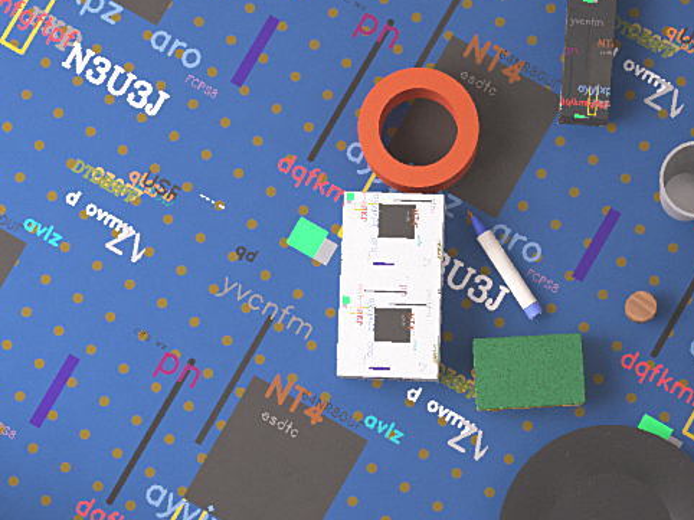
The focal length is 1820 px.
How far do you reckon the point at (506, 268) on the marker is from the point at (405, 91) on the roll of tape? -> 0.19 m
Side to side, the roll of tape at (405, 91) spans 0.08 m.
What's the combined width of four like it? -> 0.32 m
